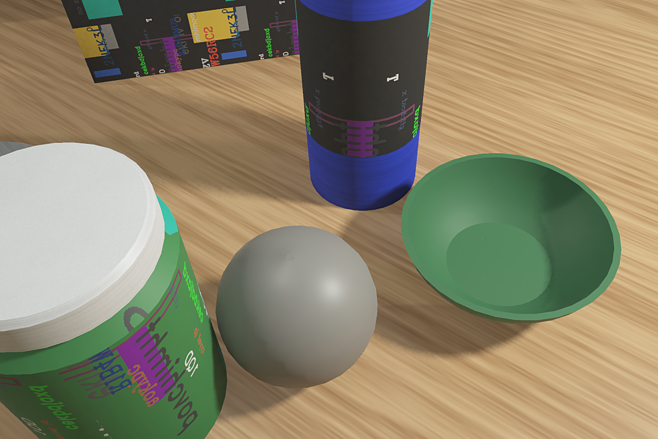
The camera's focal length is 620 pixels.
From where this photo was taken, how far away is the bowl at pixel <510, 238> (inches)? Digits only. 12.3
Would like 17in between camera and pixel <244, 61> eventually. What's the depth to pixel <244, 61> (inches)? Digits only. 16.6
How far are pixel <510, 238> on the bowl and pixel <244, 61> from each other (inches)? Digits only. 8.7
